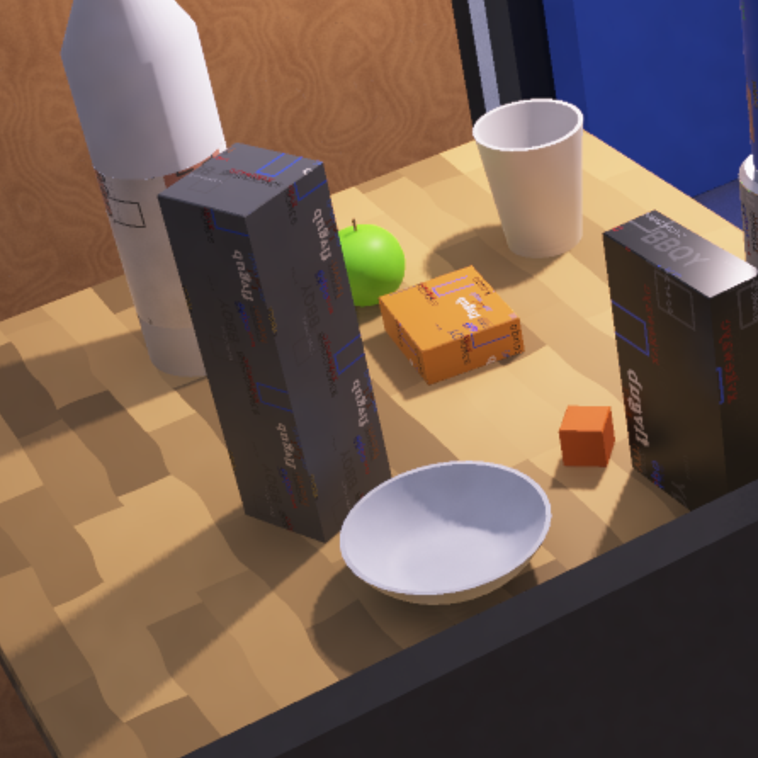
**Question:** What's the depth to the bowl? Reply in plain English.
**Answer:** It's 1.169 m away.

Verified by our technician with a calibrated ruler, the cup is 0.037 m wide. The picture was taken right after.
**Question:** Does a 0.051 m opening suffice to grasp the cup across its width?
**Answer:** yes

